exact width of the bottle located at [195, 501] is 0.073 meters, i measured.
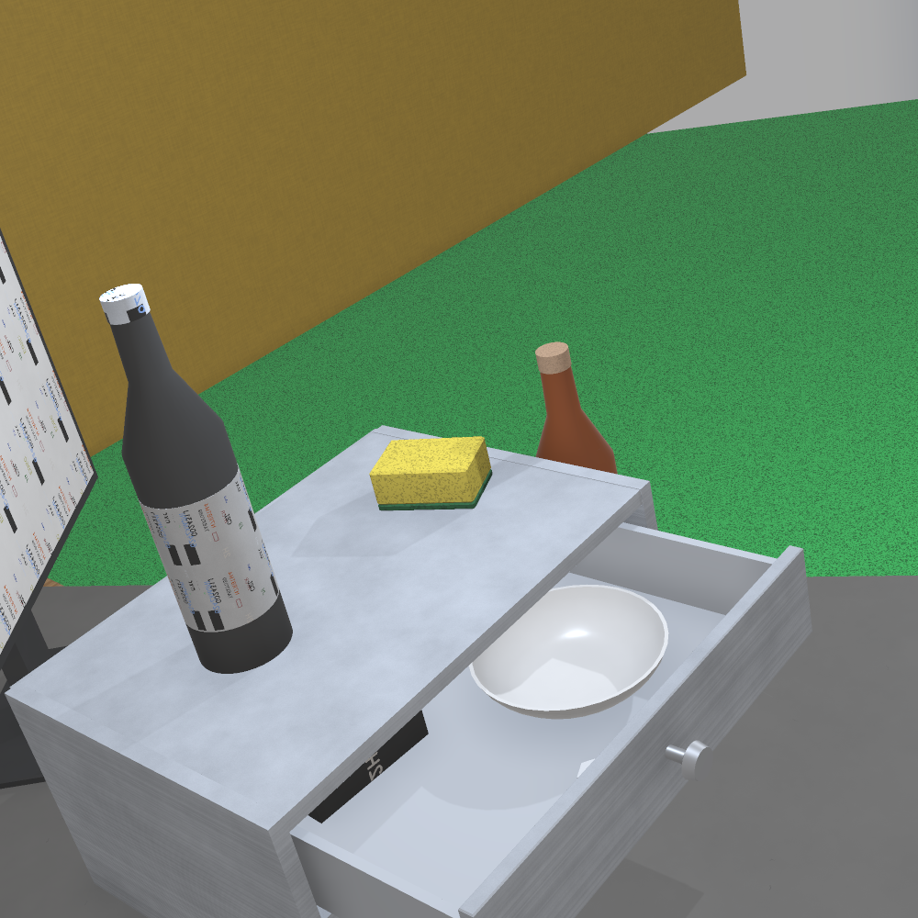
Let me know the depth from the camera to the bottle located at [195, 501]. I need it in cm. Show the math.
True size ≈ 7.3 cm (as stated)
Edges: (137, 494), (235, 461)
Size in pixels = sqrt((235 - 137)^2 + (494 - 461)^2) = 103 px
Focal length ≈ 1340 px
Depth = focal length * true size / size in pixels = 1340 * 7.3 / 103 = 95.0 cm
